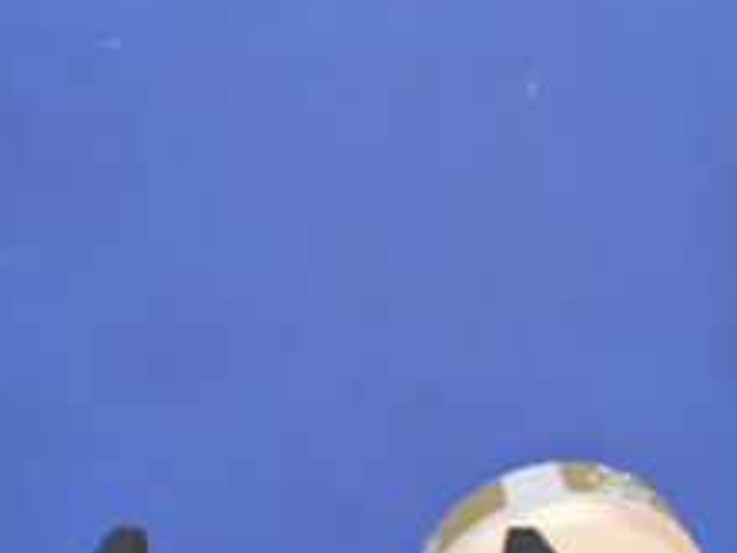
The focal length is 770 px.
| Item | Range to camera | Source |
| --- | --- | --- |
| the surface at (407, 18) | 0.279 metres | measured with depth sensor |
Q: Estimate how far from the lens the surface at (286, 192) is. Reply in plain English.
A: The depth is 0.292 metres.
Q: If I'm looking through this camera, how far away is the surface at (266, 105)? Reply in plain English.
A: It's 0.288 metres away.
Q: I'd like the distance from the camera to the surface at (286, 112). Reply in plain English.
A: The depth is 0.287 metres.
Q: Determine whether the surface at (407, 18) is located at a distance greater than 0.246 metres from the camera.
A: Yes
